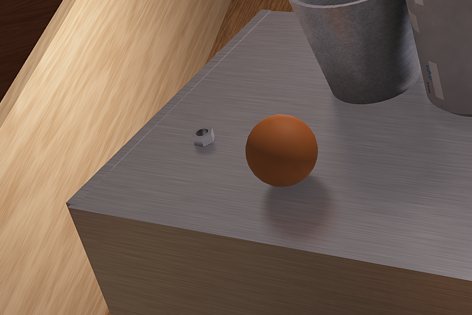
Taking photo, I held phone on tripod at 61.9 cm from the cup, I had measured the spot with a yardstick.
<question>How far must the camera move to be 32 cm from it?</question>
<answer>29.9 cm</answer>
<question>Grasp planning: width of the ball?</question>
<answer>3.2 cm</answer>
